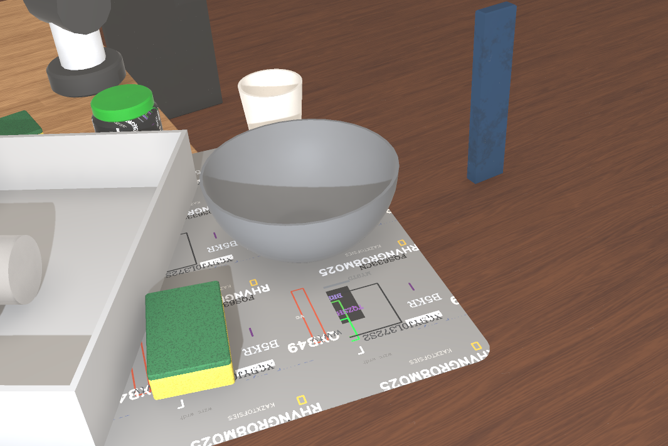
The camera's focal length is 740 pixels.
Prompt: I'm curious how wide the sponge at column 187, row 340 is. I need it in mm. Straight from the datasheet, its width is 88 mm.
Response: 88 mm

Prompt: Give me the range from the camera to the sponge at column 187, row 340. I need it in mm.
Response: 809 mm

